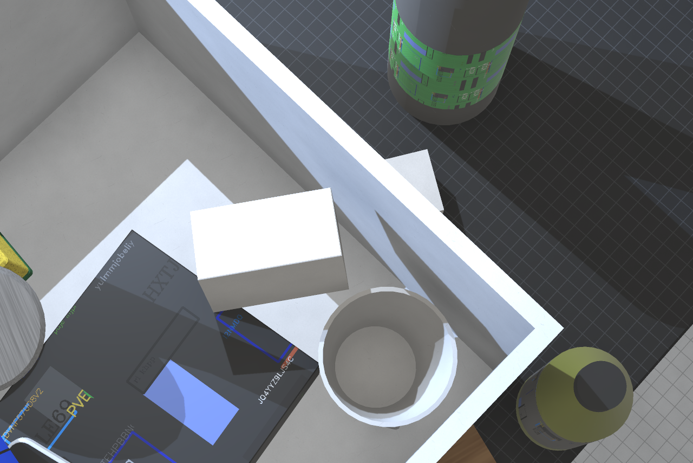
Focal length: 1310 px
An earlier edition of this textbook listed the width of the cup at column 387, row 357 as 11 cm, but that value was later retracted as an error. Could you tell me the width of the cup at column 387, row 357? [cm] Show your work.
Distance ~ 84.8 cm
Opposite edges: (318, 356), (457, 356)
Size in pixels = 457 - 318 = 139 px
Actual size = distance * size in pixels / focal length = 84.8 * 139 / 1310 = 9.0 cm
